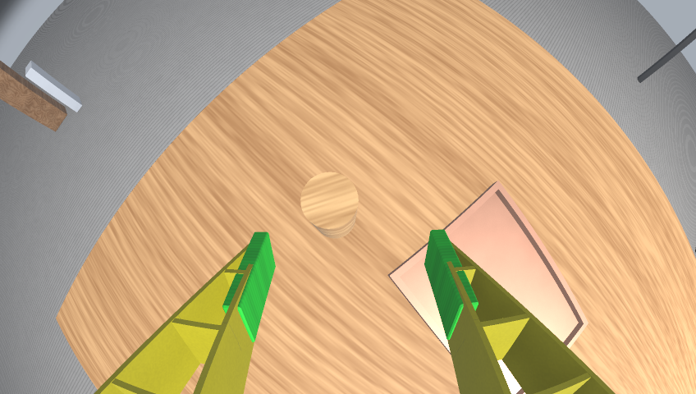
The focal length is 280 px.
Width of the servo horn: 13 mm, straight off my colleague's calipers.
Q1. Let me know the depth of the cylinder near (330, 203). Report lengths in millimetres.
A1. 172

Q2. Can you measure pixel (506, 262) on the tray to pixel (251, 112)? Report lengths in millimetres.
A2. 289

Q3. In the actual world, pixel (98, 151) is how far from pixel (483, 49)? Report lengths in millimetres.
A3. 1649

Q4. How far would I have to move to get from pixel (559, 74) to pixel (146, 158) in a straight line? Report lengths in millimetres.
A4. 1405

